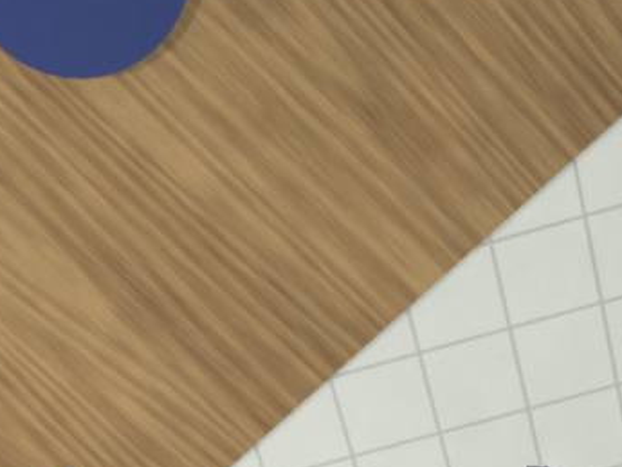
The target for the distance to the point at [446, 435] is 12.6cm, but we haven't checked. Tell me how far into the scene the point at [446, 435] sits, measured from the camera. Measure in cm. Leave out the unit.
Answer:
40.9
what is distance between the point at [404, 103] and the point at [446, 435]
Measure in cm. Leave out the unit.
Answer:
16.4
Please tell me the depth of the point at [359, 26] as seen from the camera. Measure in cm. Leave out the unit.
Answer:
34.7
